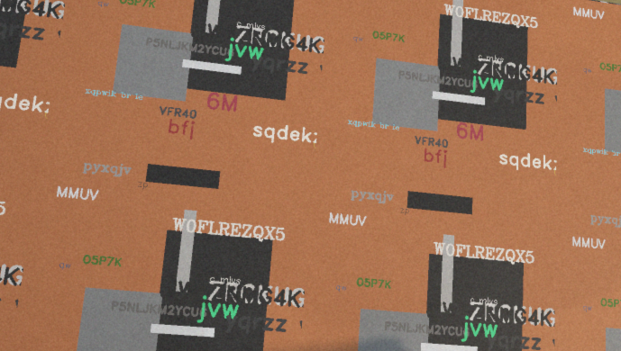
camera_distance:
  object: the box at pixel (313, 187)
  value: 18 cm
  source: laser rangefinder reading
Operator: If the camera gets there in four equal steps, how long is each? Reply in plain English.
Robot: It works out to 4.5 cm.
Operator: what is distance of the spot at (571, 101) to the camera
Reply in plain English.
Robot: The camera is 19.6 cm from the spot at (571, 101).
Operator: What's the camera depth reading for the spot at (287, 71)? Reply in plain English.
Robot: That's 18.5 cm.
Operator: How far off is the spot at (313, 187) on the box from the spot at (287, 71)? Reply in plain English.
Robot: 3.3 cm
